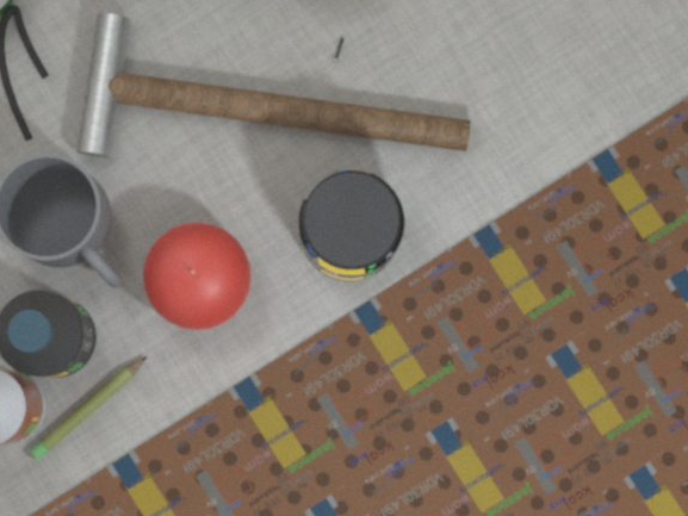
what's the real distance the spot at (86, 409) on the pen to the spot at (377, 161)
I'd say 0.3 m.
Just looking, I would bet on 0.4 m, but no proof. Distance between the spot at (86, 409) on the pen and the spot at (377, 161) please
~0.3 m
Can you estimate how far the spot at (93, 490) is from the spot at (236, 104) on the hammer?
Somewhere around 0.74 m.
